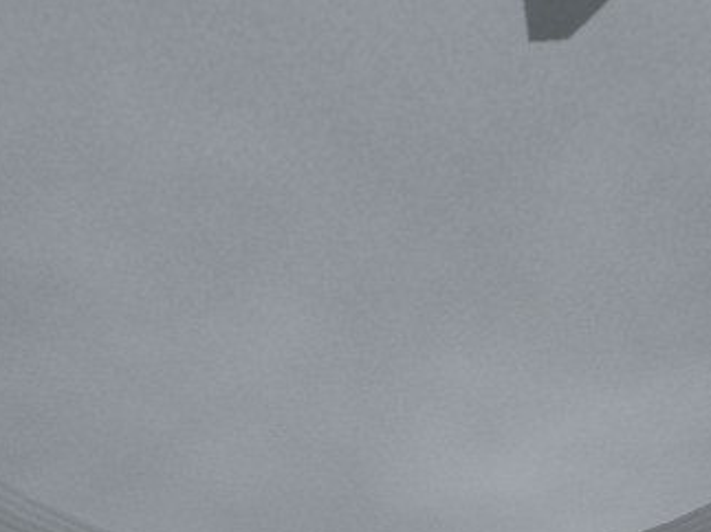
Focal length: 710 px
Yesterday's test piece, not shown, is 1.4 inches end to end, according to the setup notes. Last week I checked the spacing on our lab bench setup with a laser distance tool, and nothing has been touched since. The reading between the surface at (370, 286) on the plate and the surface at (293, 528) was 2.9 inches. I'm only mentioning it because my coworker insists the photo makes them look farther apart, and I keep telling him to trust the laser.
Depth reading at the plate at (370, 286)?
around 4.3 inches
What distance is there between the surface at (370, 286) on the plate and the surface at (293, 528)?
2.9 inches
